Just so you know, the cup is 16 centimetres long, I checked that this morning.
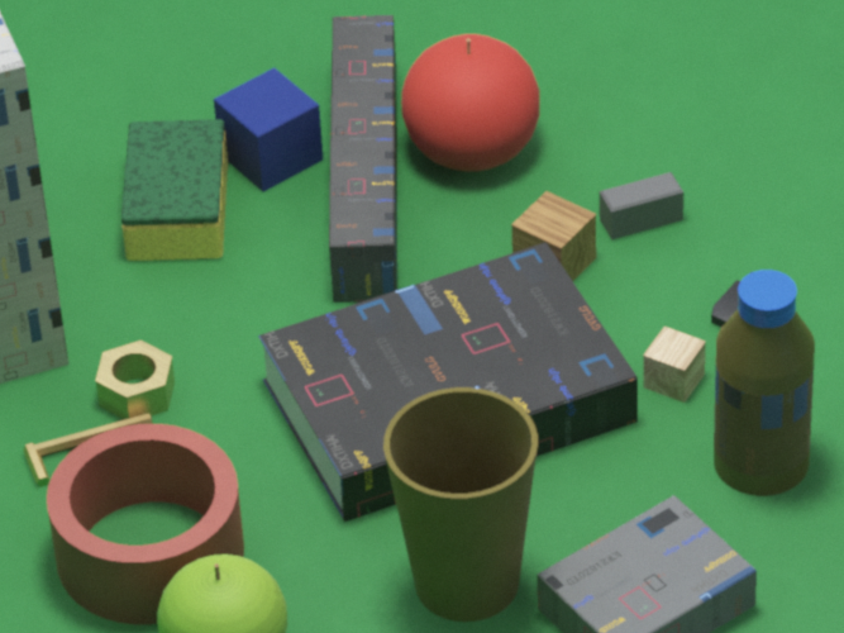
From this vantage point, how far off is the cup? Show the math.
Physical span = 16.0 cm (as stated)
Edge pixels: (448, 389), (499, 611)
Span in pixels = √((499 − 448)² + (611 − 389)²) = 228 px
Focal length ≈ 3740 px
Distance = focal length × physical span / span in pixels = 3740 × 16.0 / 228 = 262.5 cm
